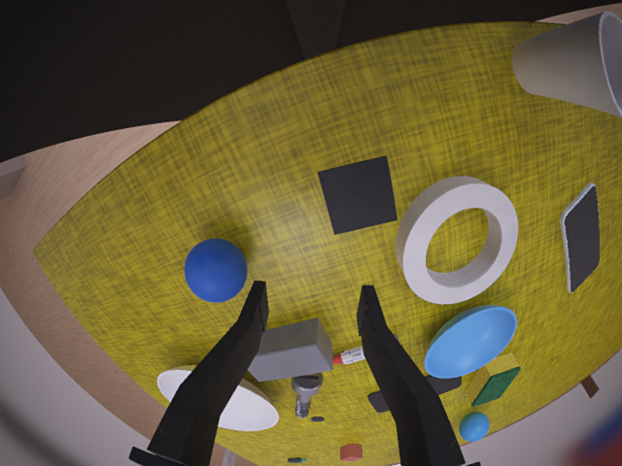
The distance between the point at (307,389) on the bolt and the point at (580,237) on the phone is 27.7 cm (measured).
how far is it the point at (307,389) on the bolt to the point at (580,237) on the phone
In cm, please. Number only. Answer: 27.7
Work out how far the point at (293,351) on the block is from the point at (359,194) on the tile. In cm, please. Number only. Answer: 11.2
